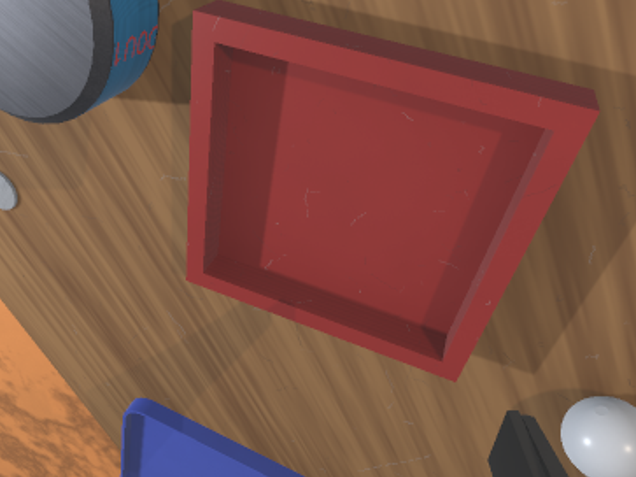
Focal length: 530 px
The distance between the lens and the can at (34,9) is 0.157 metres.
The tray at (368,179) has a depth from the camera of 0.191 metres.
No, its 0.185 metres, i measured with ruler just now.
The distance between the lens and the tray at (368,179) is 0.185 metres.
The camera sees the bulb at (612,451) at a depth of 0.186 metres.
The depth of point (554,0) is 0.144 metres.
